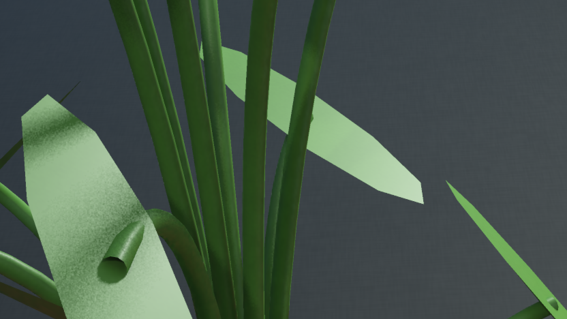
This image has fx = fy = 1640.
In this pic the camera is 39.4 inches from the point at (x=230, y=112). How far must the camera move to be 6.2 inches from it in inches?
33.2 inches
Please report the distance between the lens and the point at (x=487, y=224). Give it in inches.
approx. 15.6 inches
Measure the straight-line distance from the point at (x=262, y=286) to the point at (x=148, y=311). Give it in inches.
approx. 3.4 inches
